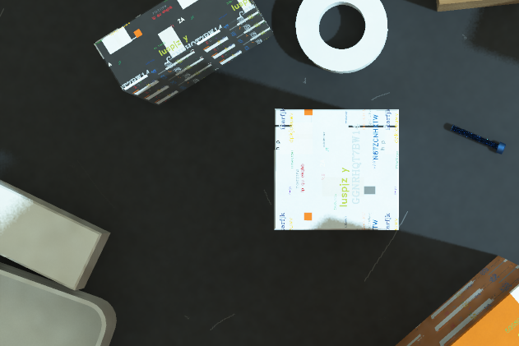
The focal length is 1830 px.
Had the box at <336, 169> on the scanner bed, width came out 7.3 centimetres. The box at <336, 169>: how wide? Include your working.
Actual span = 7.3 cm (from the question)
Answer: 7.3 cm
